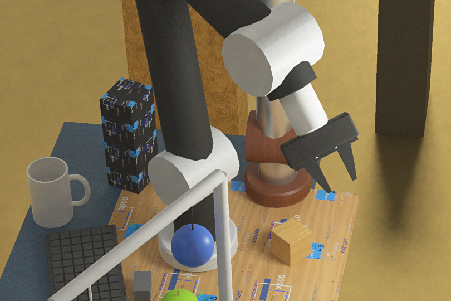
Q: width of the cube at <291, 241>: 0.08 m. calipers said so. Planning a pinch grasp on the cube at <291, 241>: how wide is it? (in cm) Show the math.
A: True size ≈ 8.0 cm (given)
There's nothing to calculate: the width is 8.0 cm.
